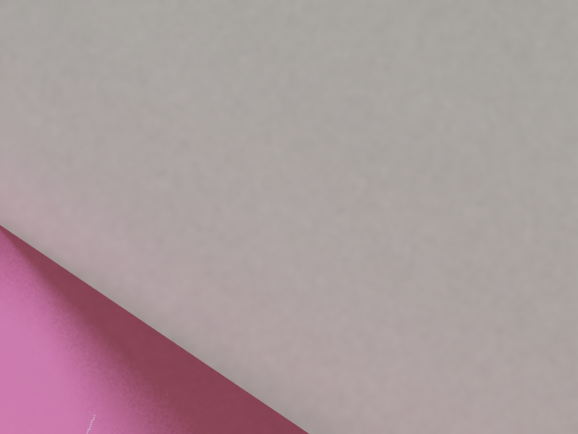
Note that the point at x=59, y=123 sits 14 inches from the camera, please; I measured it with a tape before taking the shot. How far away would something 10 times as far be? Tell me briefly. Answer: That would be 140 inches.
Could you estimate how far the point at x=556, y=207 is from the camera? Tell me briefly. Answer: Depth: 9.8 inches.
